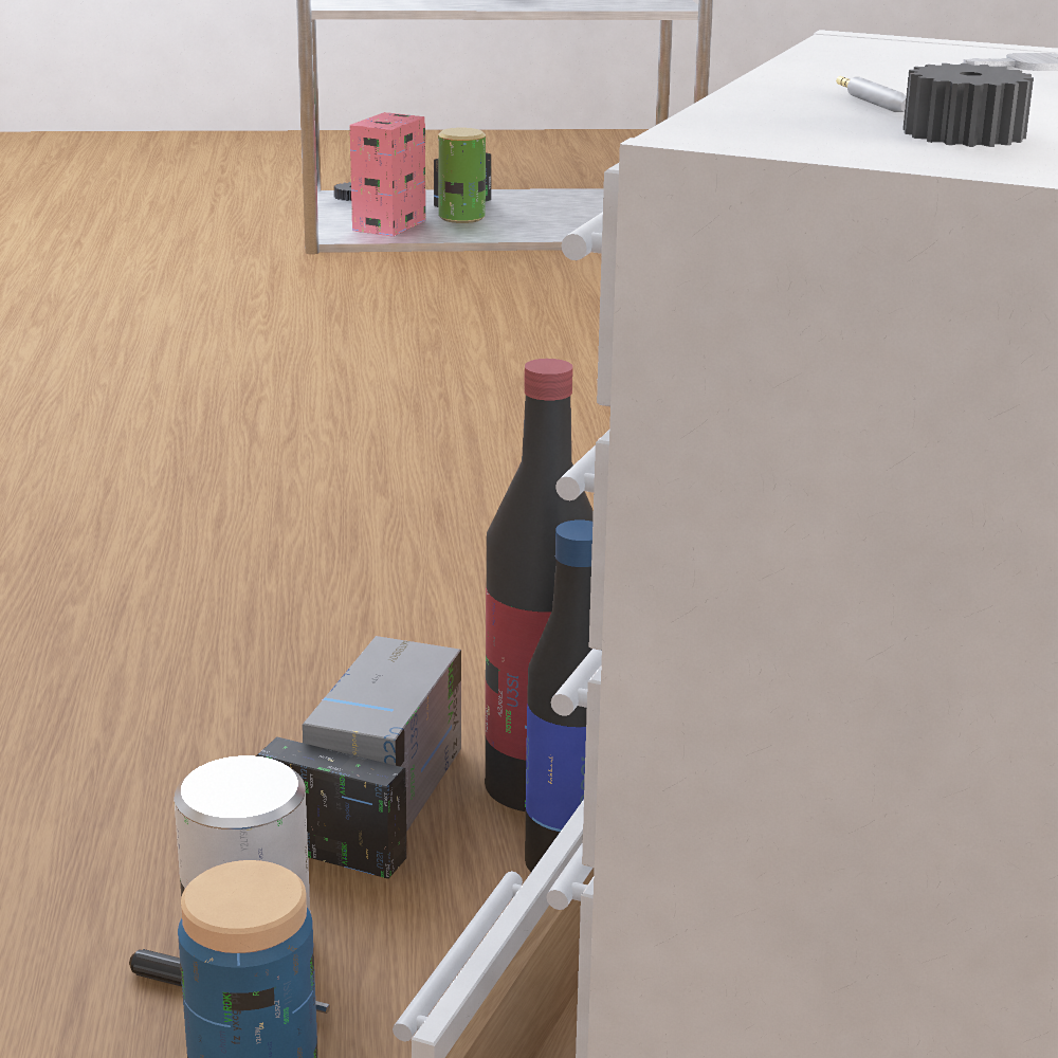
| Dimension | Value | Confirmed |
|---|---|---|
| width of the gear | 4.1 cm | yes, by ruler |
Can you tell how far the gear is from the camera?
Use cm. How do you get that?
Physical size = 4.1 cm (as stated)
Edge pixels: (905, 98), (1029, 110)
Apparent size = √((1029 - 905)² + (110 - 98)²) = 125 px
Focal length ≈ 1840 px
Depth = focal length × physical size / apparent size = 1840 × 4.1 / 125 = 60.4 cm
